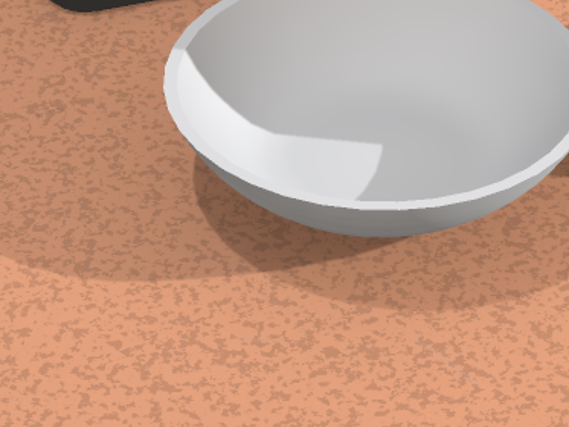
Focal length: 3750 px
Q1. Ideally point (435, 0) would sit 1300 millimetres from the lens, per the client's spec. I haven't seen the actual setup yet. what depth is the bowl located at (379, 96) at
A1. about 867 millimetres

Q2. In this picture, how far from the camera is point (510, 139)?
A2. about 850 millimetres

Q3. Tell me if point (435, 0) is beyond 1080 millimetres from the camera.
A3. no

